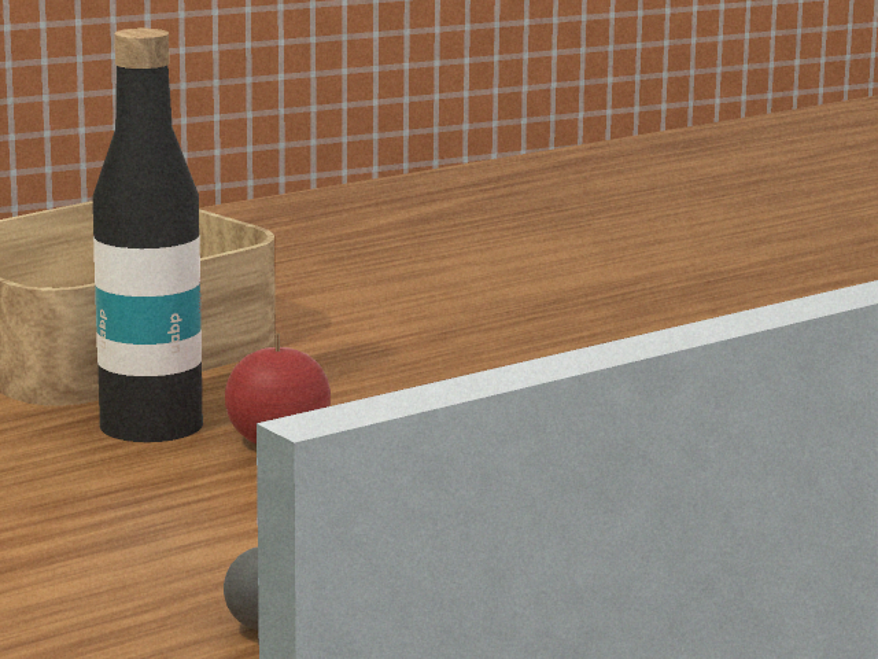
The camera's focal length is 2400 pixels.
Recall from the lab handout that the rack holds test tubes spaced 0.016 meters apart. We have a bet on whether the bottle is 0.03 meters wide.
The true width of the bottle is 0.06 meters.
